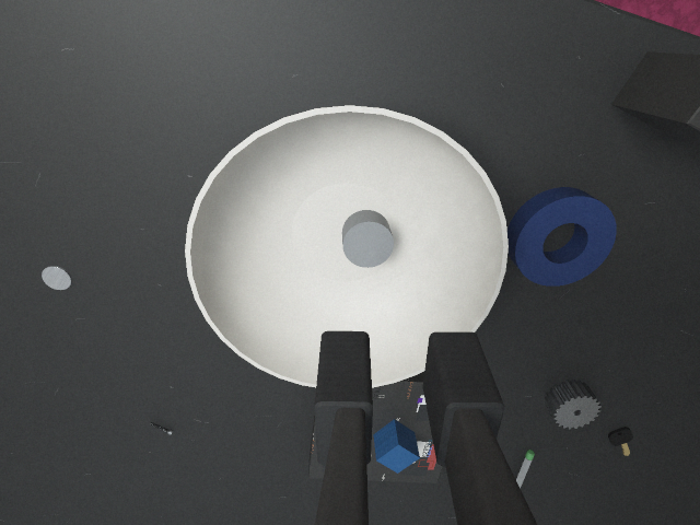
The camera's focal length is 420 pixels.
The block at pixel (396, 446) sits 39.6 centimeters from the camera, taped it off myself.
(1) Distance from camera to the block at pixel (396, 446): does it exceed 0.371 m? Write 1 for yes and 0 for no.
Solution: 1
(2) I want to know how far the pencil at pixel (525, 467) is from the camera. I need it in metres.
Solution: 0.494 m
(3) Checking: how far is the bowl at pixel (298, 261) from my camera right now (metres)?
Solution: 0.355 m
